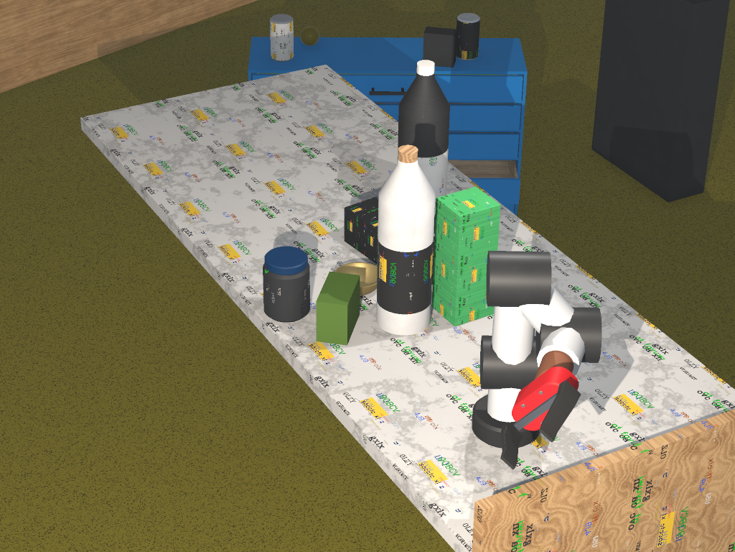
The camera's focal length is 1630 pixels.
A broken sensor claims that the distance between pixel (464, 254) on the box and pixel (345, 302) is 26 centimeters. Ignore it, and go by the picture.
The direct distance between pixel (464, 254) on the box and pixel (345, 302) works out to 20 centimeters.
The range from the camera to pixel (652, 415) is 244 centimeters.
